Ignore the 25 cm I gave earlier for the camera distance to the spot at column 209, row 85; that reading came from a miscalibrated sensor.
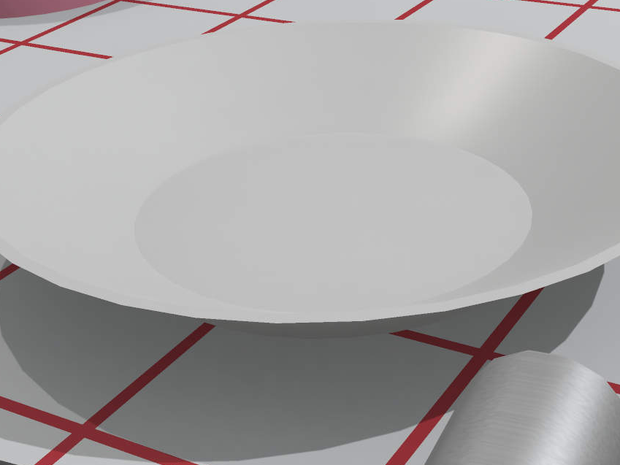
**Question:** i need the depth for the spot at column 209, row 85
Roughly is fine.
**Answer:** 33 cm

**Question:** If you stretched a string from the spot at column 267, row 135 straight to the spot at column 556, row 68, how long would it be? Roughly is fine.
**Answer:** 8 cm

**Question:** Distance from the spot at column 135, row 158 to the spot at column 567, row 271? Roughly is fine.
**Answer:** 13 cm

